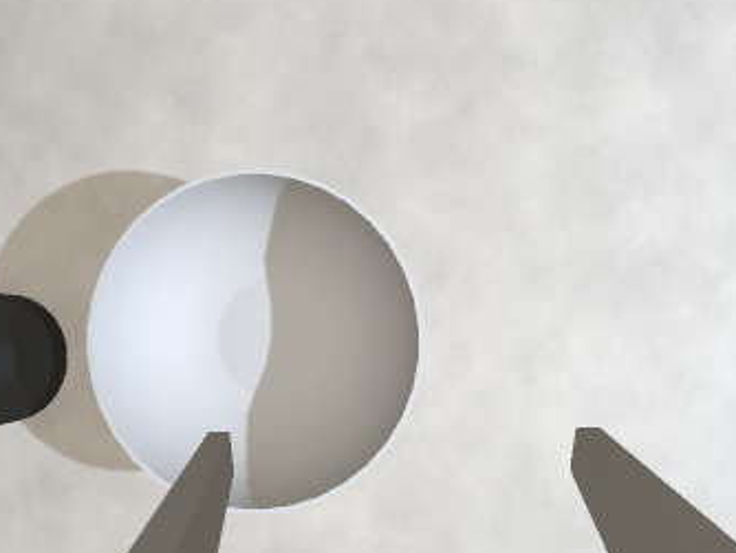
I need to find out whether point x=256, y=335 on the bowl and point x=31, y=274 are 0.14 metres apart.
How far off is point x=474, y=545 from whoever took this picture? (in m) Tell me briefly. The camera is separated from point x=474, y=545 by 0.373 metres.
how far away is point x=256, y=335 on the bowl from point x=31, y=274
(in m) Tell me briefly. Straight-line distance, point x=256, y=335 on the bowl to point x=31, y=274: 0.169 metres.
